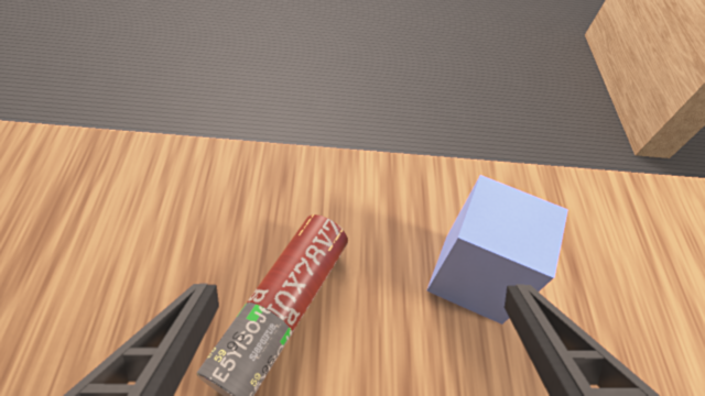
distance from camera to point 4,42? The distance between the lens and point 4,42 is 146.9 cm.
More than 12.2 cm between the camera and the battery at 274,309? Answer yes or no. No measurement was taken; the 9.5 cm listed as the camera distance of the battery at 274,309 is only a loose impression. yes
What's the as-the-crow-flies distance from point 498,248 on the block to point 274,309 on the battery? The 3D distance between point 498,248 on the block and point 274,309 on the battery comes to 7.2 cm.
